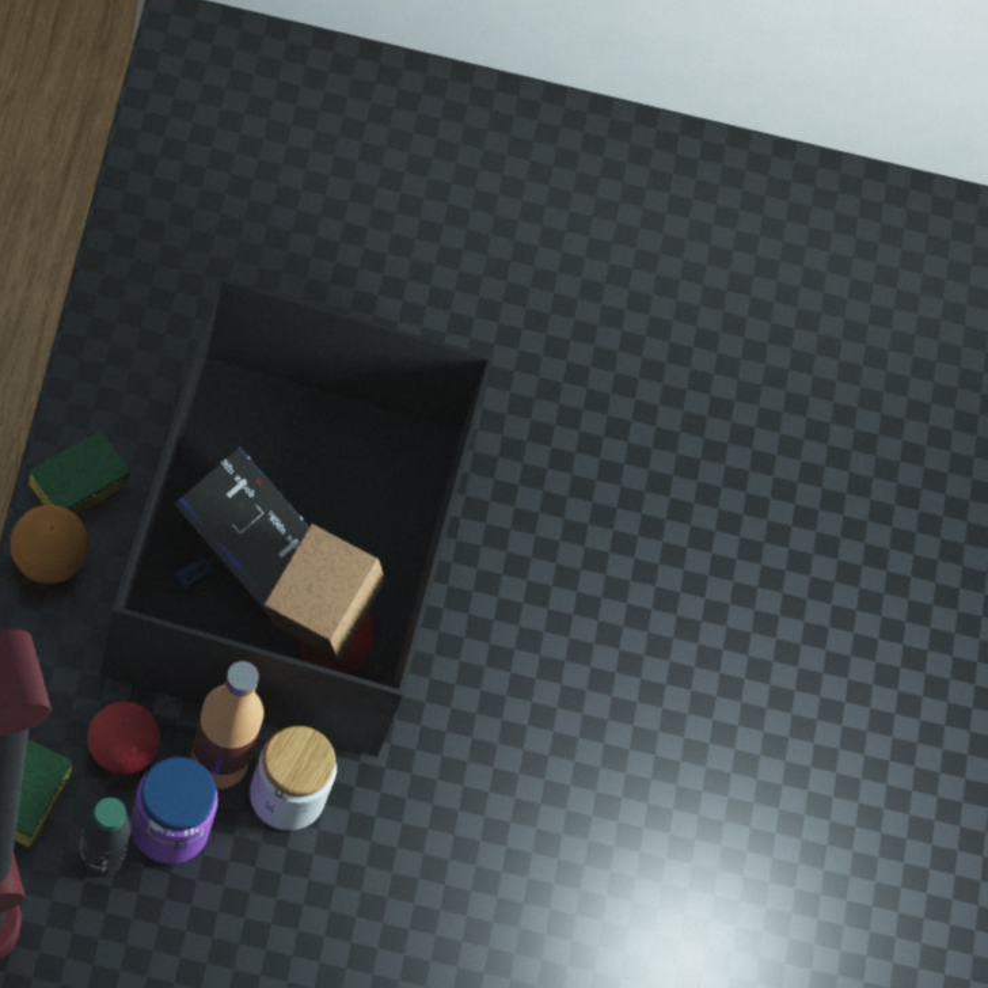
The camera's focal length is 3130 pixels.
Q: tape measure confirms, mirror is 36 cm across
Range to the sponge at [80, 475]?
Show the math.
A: Physical size ≈ 9.6 cm
Endpoints: (41, 499), (117, 454)
Size in the image = sqrt((117 - 41)^2 + (499 - 454)^2) = 88 px
Distance from the camera = focal length * physical size / size in the image = 3130 * 9.6 / 88 = 341.5 cm
